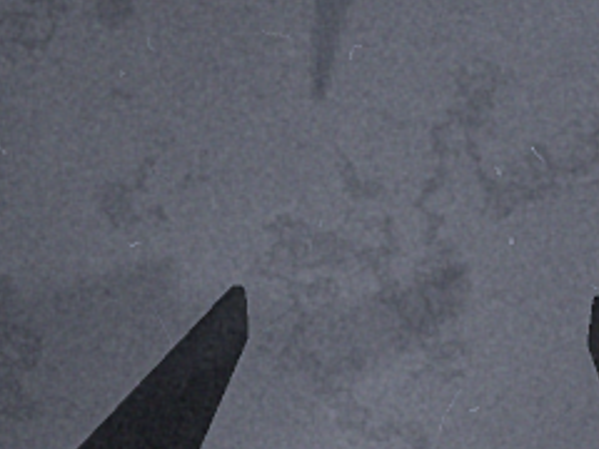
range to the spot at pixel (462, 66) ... 17.5 cm
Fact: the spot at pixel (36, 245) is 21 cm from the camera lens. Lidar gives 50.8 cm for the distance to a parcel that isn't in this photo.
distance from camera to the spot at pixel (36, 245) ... 21 cm
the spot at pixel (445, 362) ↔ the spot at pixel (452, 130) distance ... 7.2 cm
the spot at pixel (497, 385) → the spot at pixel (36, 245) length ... 14.2 cm
